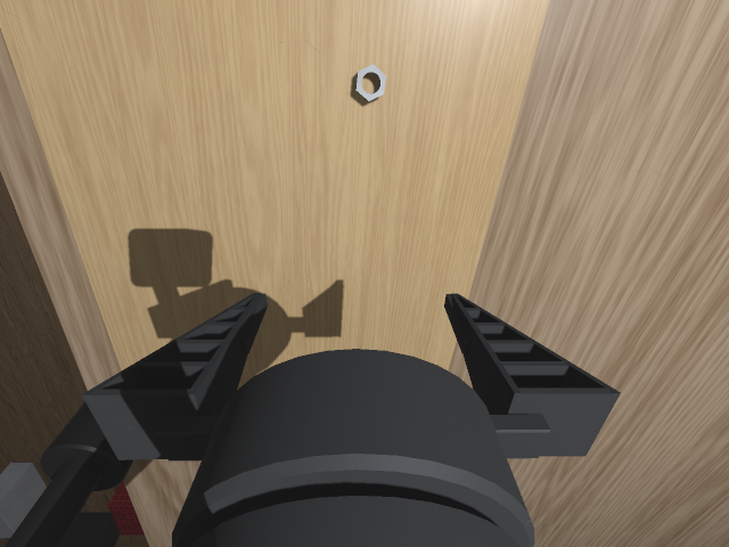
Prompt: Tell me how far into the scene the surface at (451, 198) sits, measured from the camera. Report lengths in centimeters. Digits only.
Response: 28.5

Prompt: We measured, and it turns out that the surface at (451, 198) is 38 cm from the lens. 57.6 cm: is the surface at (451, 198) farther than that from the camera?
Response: no

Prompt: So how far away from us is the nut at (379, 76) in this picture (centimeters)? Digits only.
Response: 30.7

